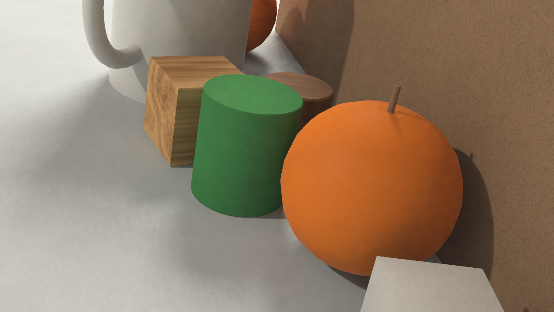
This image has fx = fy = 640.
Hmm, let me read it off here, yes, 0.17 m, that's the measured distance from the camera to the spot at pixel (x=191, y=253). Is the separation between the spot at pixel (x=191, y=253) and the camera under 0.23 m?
Yes
